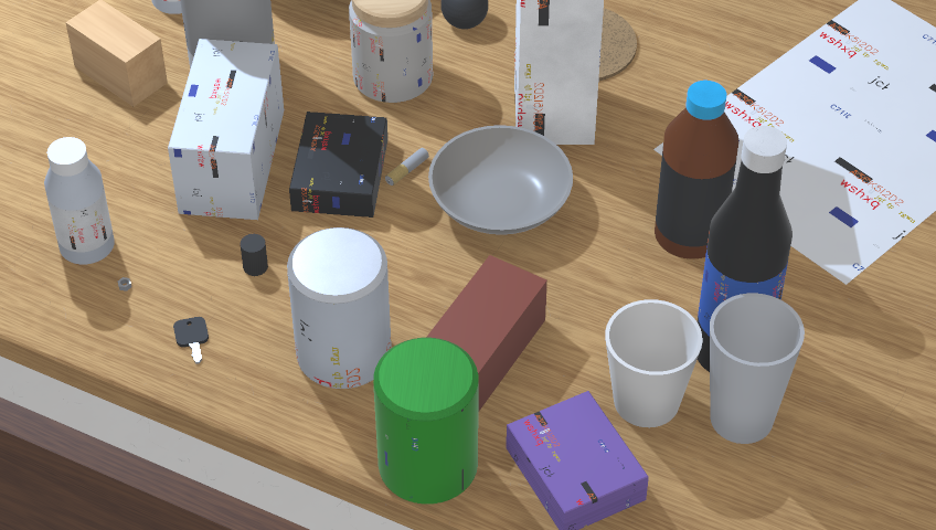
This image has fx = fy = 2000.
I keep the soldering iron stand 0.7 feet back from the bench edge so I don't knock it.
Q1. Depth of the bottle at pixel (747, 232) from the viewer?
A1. Around 4.7 feet

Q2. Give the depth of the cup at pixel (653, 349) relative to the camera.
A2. Around 5 feet

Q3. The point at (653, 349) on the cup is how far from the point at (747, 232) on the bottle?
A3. Around 0.5 feet

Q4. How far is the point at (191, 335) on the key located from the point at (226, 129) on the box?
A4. Around 0.6 feet

